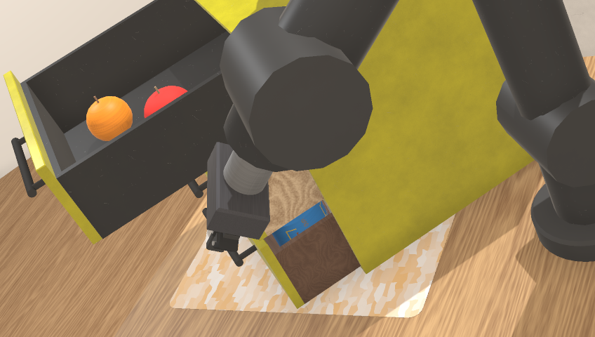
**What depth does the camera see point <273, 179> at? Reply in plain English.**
I'd say 1.084 m.

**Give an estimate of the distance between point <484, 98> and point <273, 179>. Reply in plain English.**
Straight line: 0.291 m.

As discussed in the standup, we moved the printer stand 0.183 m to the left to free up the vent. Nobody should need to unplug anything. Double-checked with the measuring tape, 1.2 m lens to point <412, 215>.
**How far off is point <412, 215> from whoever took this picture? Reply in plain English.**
I'll go with the given 1.2 m.

